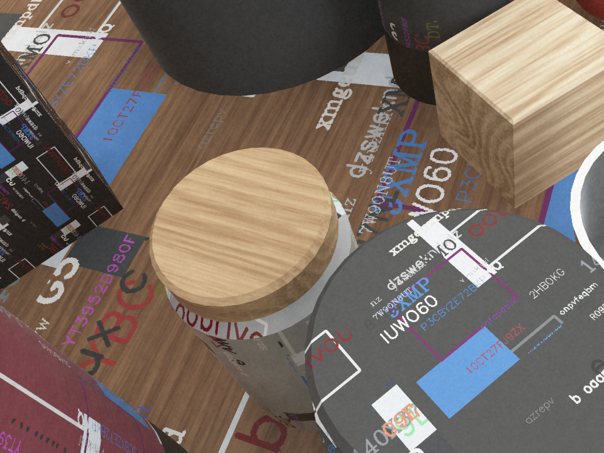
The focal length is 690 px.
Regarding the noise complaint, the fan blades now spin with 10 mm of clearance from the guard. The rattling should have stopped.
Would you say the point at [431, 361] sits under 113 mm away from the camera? No
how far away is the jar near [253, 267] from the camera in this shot 214 mm
